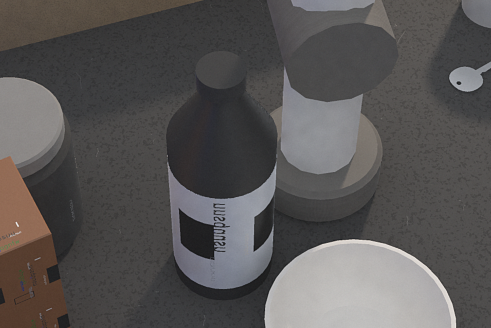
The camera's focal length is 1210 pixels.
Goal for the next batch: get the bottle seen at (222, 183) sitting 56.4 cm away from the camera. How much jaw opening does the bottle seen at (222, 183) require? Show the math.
Distance from the camera ≈ 76.3 cm
Edge pixels: (168, 175), (275, 175)
Size in pixels = 275 − 168 = 107 px
Physical size = distance from the camera × size in pixels / focal length = 76.3 × 107 / 1210 = 6.7 cm
